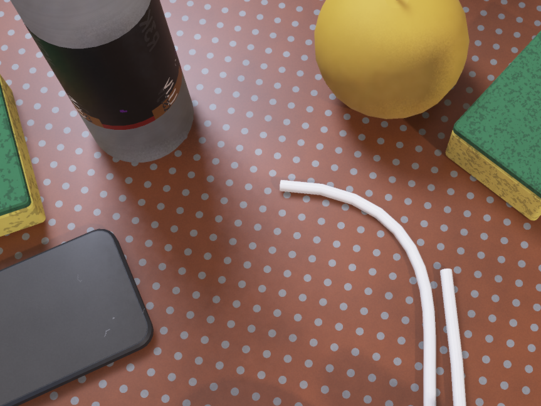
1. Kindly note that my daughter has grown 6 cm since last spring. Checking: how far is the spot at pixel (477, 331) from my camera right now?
40.3 cm
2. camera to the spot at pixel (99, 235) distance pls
42.9 cm
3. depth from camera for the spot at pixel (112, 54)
35.4 cm
